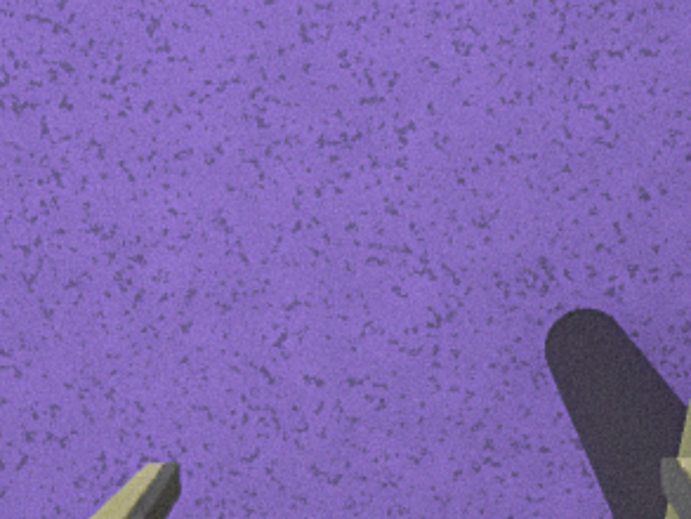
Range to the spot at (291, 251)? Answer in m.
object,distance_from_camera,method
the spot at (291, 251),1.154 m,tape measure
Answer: 1.154
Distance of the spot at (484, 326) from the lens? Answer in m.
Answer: 1.15
